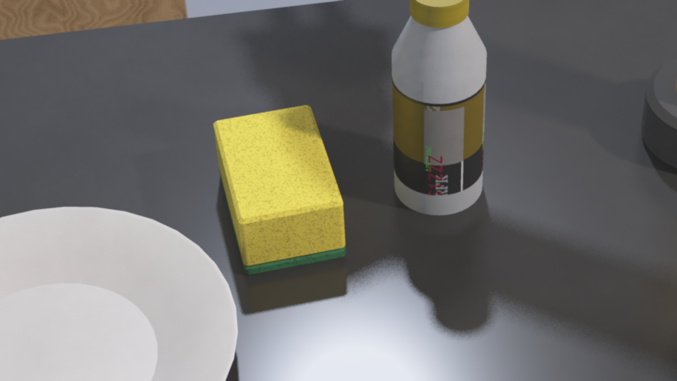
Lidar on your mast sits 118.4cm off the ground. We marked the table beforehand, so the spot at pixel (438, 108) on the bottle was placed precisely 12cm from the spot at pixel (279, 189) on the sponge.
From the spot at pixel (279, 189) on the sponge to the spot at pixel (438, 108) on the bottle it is 12cm.
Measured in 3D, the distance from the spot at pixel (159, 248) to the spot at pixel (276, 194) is 8.8cm.
